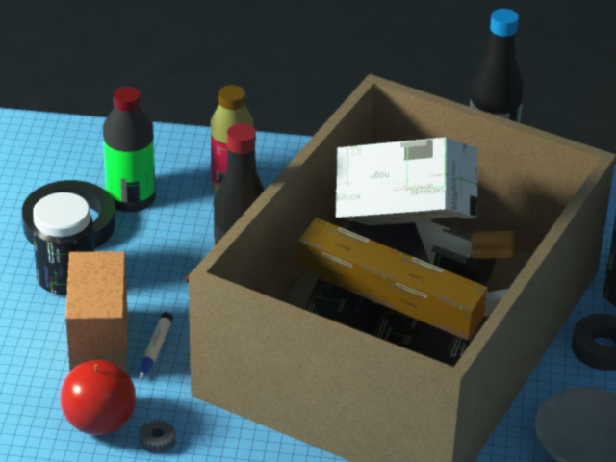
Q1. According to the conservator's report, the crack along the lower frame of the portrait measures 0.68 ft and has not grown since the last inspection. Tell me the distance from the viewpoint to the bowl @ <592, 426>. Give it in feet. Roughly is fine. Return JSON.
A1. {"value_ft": 7}

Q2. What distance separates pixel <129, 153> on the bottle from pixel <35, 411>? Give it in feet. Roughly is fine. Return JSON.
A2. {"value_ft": 1}

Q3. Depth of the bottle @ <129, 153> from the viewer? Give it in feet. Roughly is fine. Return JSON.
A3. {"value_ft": 7}

